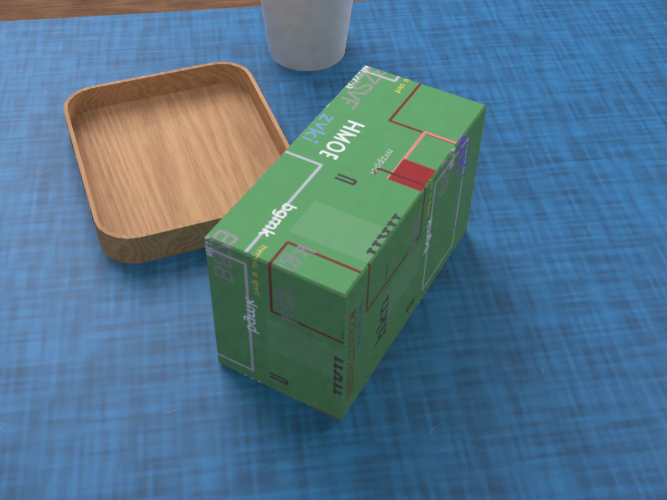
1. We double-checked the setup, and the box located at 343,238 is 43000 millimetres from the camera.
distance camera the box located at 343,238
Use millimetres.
It looks closer to 353 millimetres, so I'd double-check that 43000 millimetres.
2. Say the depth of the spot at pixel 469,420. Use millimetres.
Approximately 389 millimetres.
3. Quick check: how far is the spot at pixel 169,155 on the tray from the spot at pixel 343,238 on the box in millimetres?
Around 178 millimetres.
